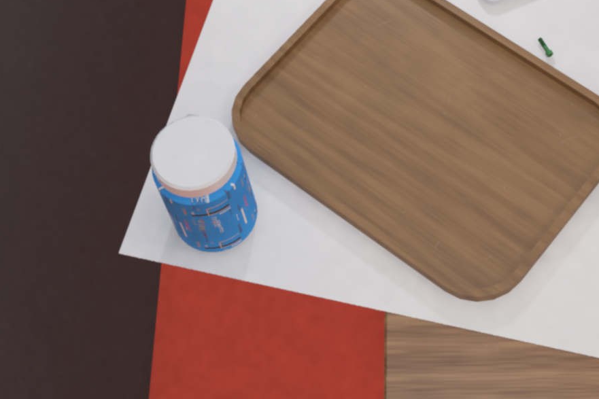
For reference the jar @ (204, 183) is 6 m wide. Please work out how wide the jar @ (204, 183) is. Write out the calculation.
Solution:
6 m can't be right, so I'll go by the picture.
Depth ≈ 94.3 cm
Edges: (161, 197), (245, 170)
Size in the image = √((245 − 161)² + (197 − 170)²) = 88 px
Focal length ≈ 1320 px
Physical size = depth × size in the image / focal length = 94.3 × 88 / 1320 = 6.3 cm
